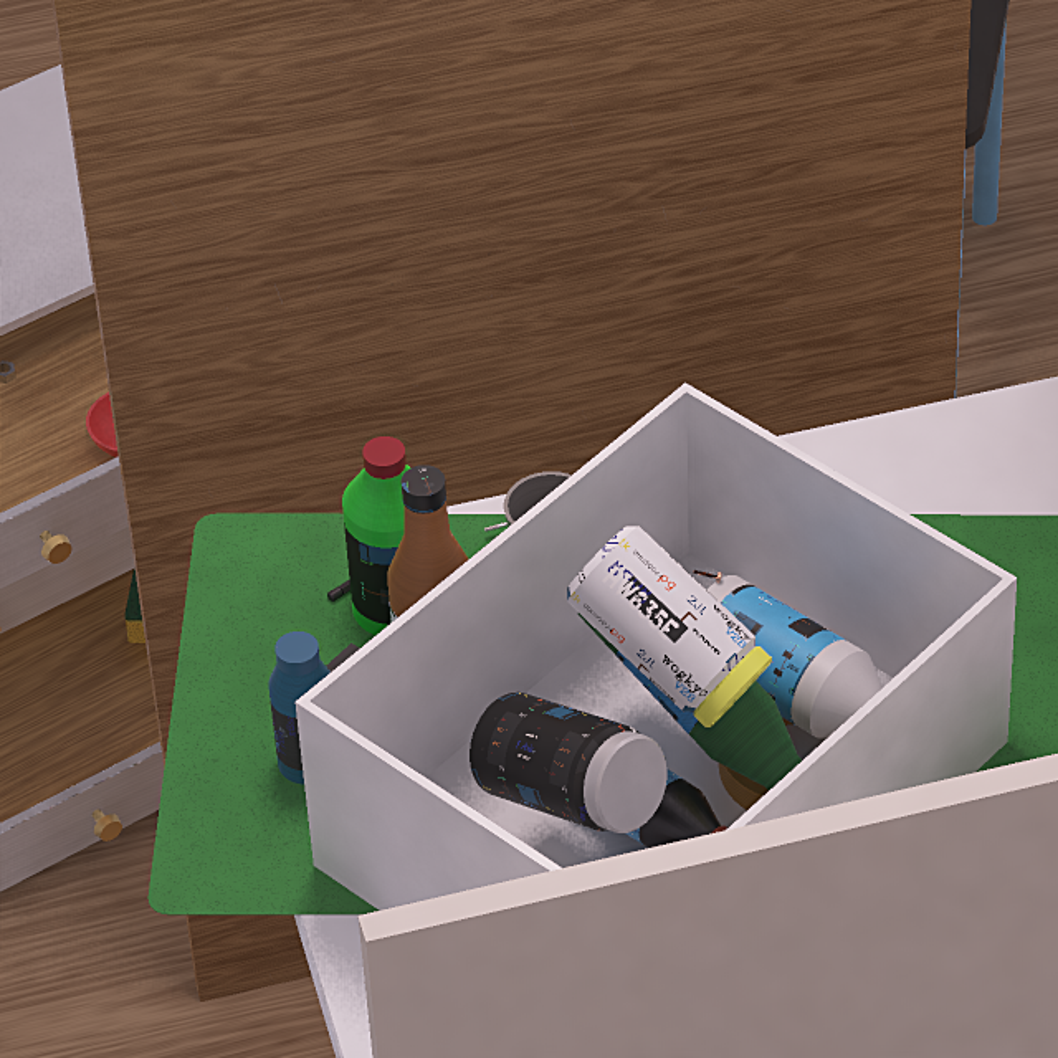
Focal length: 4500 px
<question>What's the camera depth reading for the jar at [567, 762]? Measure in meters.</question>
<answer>3</answer>
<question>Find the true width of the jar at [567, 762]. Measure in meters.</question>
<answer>0.07</answer>
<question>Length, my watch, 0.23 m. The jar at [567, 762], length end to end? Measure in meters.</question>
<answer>0.14</answer>
